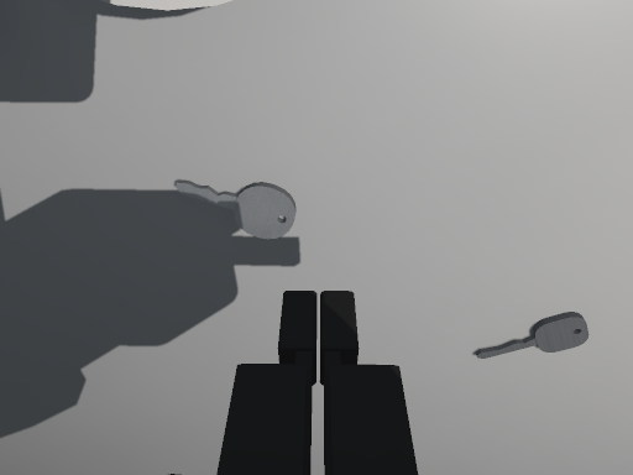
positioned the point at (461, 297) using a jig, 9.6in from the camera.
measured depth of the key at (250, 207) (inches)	8.2
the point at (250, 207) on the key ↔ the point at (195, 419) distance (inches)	8.6
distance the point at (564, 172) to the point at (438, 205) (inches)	2.3
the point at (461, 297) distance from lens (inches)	9.6
